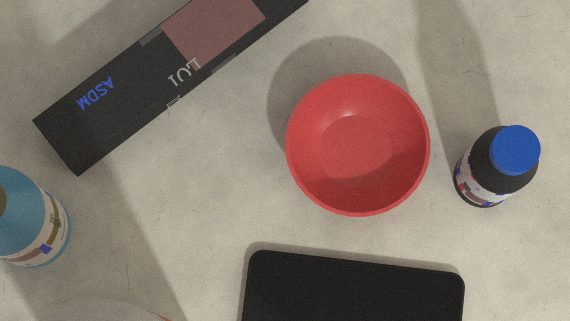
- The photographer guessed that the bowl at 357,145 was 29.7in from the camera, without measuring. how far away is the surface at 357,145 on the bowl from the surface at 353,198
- Around 1.6in.
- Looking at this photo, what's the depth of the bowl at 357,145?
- Around 34.7in.
